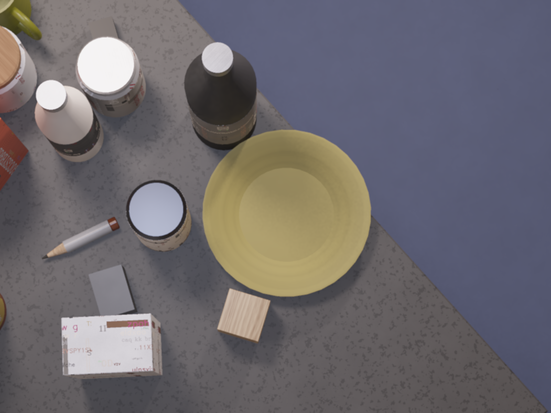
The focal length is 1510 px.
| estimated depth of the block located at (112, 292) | 1.68 m |
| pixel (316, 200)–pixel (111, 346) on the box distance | 0.32 m |
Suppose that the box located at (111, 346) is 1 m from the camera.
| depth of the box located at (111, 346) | 1 m |
